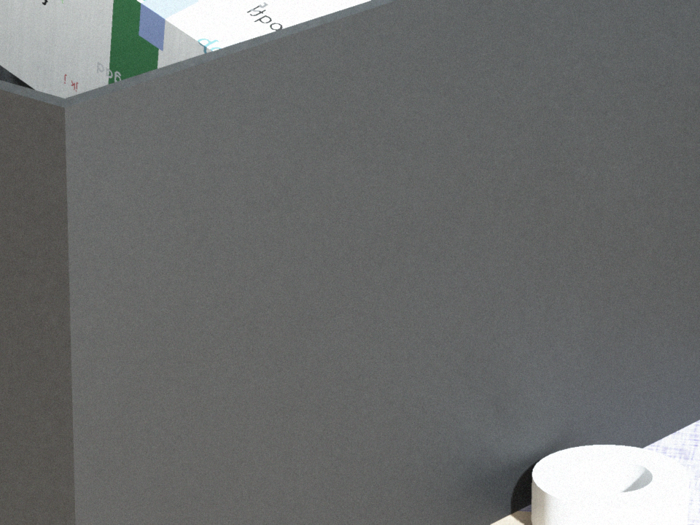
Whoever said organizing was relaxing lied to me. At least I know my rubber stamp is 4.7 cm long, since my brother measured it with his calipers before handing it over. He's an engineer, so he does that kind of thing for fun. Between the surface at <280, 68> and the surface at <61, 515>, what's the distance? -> 16.7 cm
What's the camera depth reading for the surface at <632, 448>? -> 138 cm
